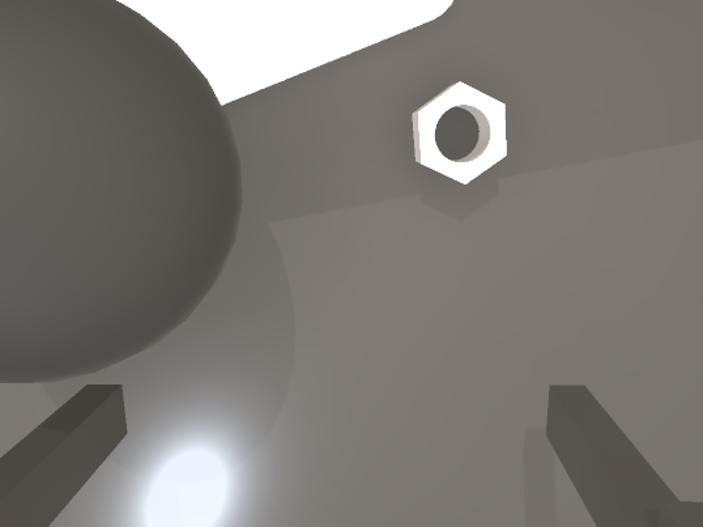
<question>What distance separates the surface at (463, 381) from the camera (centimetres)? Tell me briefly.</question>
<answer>The depth is 14.3 cm.</answer>
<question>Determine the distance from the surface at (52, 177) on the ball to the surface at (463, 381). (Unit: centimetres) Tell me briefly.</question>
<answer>Straight line: 10.9 cm.</answer>
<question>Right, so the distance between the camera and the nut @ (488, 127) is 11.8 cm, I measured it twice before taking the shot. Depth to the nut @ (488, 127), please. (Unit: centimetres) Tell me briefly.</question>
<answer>11.8 cm from the camera.</answer>
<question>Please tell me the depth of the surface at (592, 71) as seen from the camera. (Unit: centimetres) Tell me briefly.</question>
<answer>The depth is 12.3 cm.</answer>
